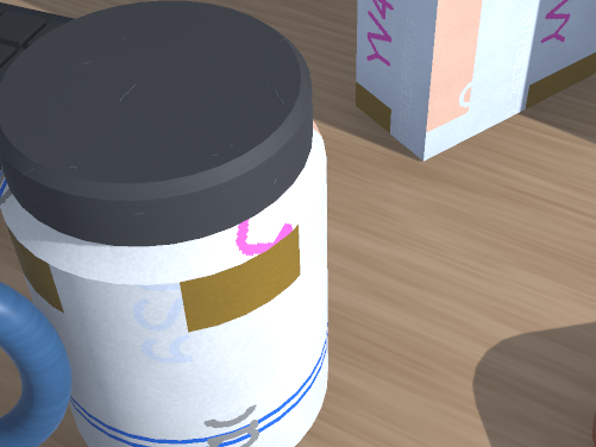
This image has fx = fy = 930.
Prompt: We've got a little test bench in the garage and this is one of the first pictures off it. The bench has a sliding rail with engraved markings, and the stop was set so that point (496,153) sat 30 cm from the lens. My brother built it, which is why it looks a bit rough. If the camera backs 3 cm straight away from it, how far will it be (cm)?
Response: 33 cm

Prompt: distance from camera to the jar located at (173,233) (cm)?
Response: 15.8 cm

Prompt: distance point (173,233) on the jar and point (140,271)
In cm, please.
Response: 1 cm

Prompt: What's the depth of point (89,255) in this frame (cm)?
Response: 16.4 cm

